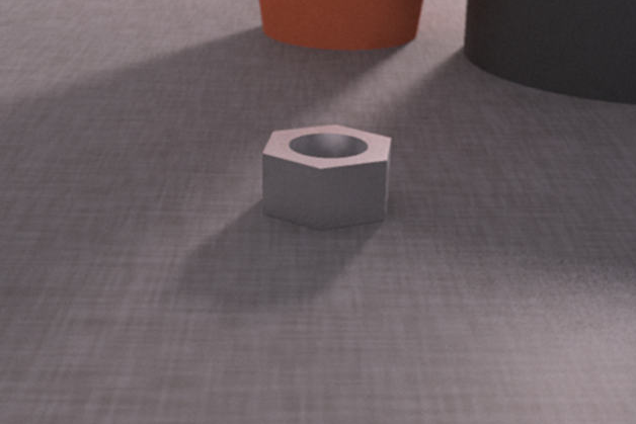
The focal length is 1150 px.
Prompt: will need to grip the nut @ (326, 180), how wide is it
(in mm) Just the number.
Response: 26

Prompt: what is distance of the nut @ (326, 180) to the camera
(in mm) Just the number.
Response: 230

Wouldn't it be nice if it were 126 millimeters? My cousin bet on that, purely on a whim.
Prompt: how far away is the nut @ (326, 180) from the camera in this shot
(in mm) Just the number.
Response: 230

